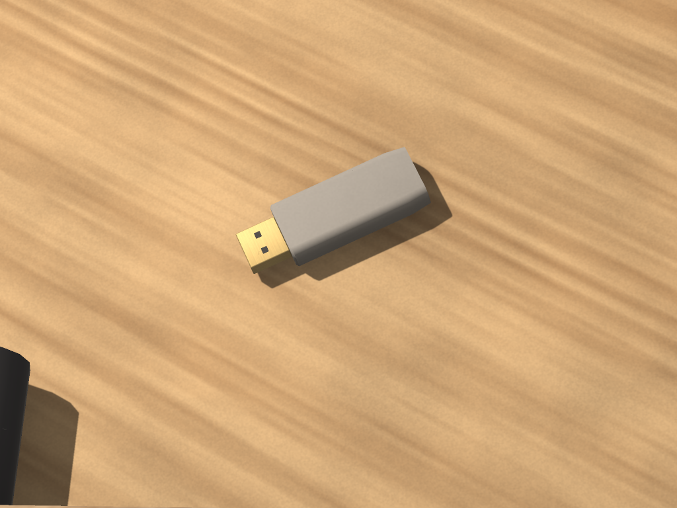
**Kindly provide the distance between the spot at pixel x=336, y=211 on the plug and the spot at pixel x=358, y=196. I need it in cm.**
approximately 0.7 centimeters

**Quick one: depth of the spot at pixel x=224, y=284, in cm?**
approximately 70.5 centimeters

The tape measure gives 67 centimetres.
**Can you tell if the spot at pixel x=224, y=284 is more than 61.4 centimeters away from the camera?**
yes

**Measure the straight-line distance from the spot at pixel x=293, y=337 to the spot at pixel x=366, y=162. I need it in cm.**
approximately 5.1 centimeters

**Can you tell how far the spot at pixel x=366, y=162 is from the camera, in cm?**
approximately 66.9 centimeters

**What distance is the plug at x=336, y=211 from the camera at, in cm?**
approximately 66.4 centimeters

